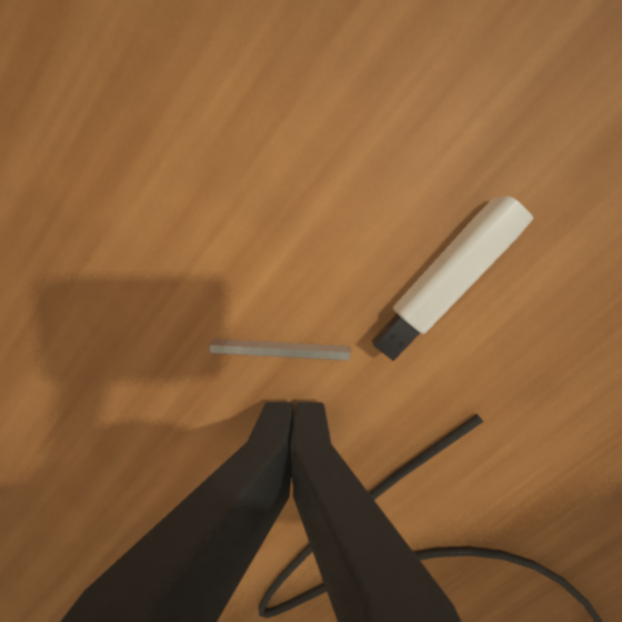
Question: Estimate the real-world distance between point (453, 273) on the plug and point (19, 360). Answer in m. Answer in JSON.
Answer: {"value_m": 0.143}

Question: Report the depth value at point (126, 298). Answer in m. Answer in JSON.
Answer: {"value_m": 0.096}

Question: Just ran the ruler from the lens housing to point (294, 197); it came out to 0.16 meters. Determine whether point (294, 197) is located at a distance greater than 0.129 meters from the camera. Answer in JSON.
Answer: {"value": true}

